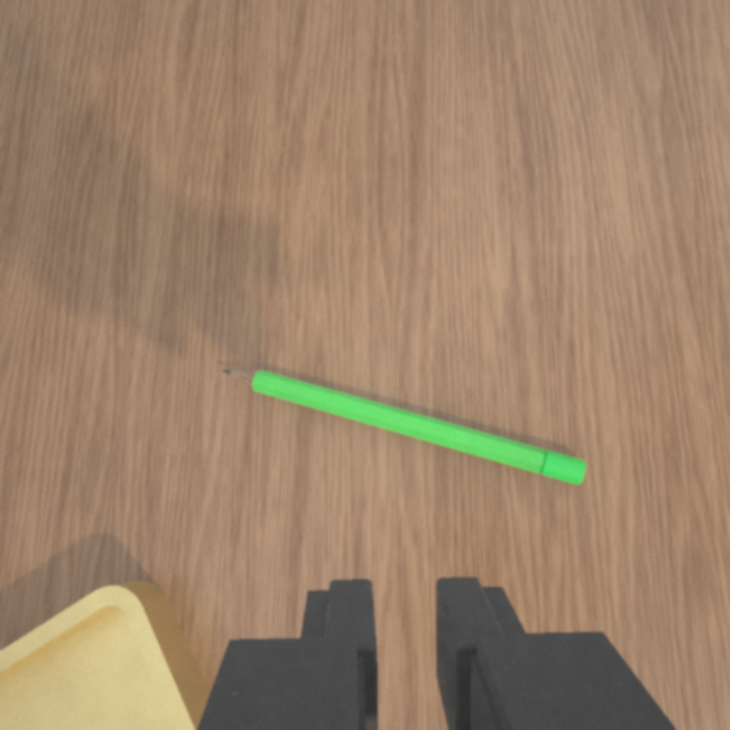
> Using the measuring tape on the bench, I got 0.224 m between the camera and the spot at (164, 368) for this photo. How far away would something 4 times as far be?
0.896 m.
